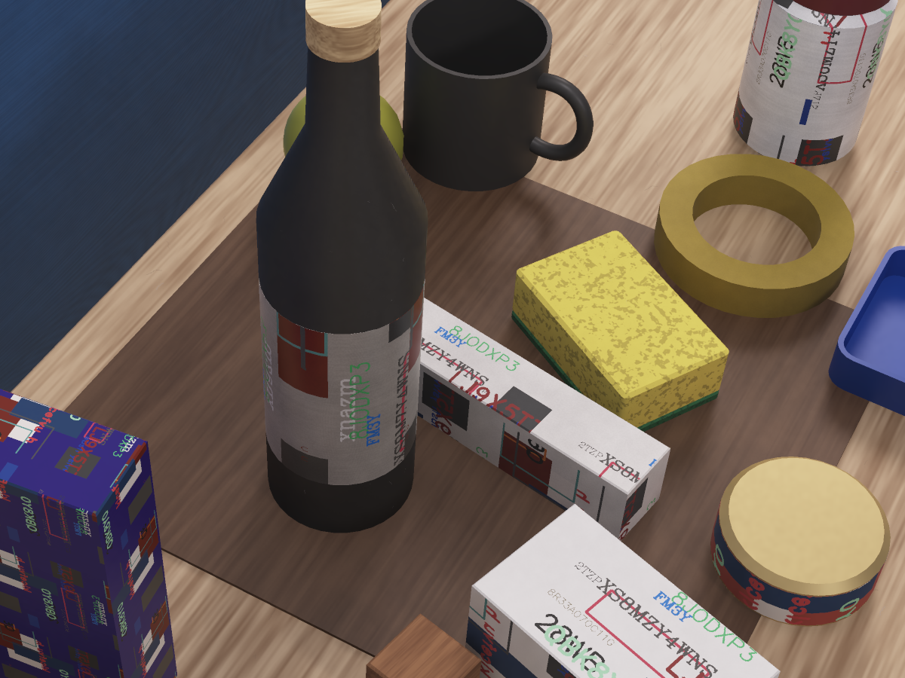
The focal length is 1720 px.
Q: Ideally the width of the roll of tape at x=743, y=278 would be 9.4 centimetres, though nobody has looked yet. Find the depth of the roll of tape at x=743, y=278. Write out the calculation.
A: True size ~ 11.2 cm
Edge pixels: (659, 212), (847, 259)
Size in the image = sqrt((847 - 659)**2 + (259 - 212)**2) = 194 px
Distance from the camera = focal length * true size / size in the image = 1720 * 11.2 / 194 = 99.3 cm
